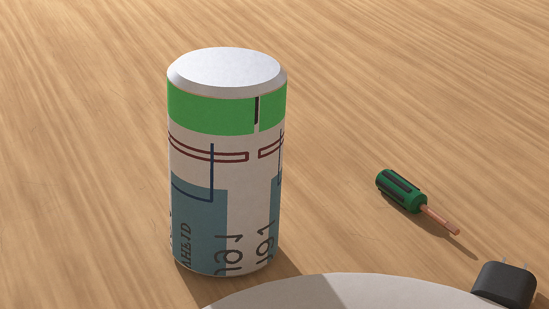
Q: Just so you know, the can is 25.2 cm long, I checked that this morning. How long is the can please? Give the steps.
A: Physical size: about 25.2 cm (from the question)
There's nothing to calculate: the length is 25.2 cm.
